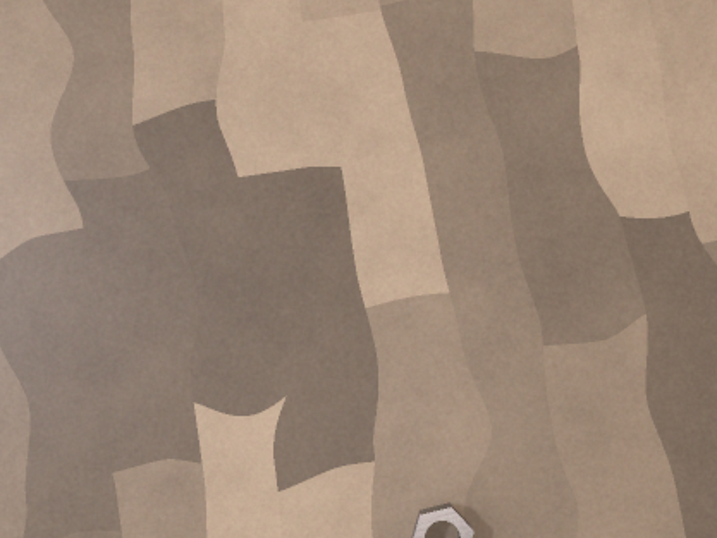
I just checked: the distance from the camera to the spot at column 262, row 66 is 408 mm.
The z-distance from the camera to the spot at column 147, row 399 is 389 mm.
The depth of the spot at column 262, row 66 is 408 mm.
